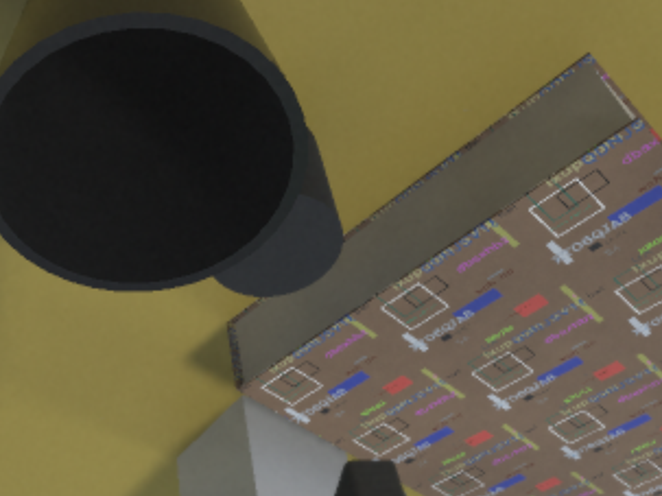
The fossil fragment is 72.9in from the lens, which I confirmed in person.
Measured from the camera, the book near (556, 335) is 12.1in away.
